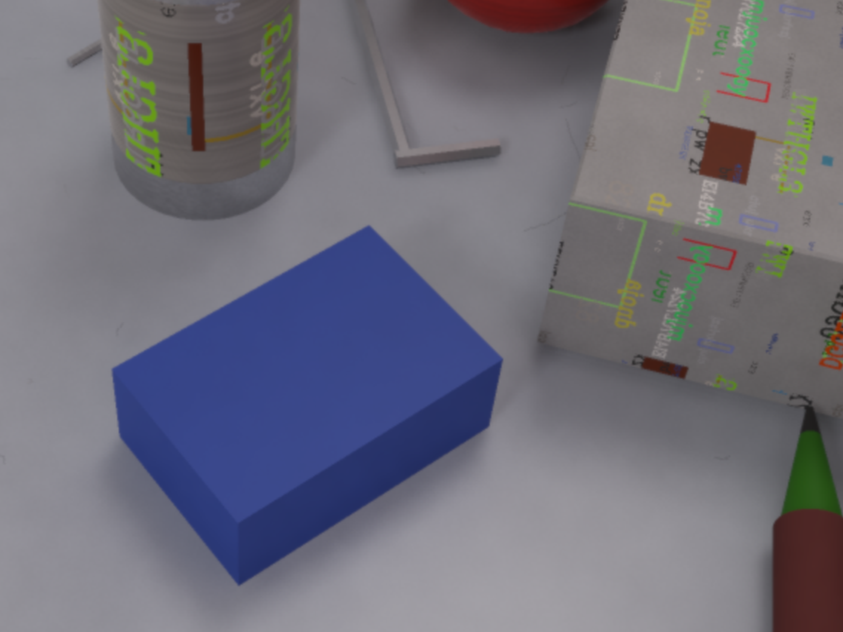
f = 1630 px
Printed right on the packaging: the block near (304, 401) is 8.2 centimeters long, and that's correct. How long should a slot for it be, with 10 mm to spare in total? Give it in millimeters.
92 mm.

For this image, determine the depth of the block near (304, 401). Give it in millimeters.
379 mm.

